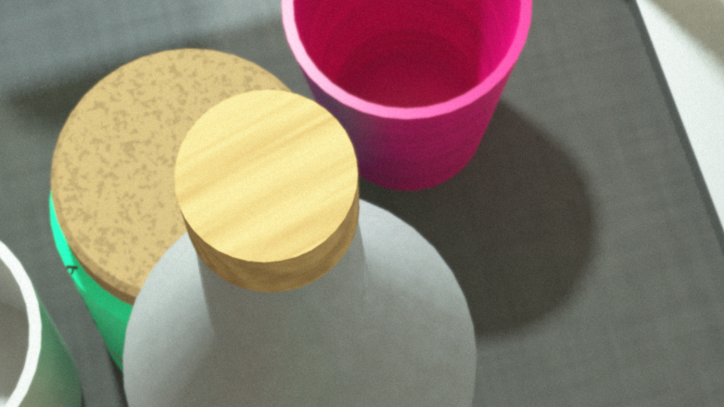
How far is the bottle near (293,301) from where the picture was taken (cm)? Estimated at 36.8 centimetres.
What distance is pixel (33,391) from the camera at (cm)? Maybe 57.6 centimetres.
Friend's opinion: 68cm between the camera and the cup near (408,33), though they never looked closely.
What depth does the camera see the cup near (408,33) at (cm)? 66.7 centimetres from the camera.
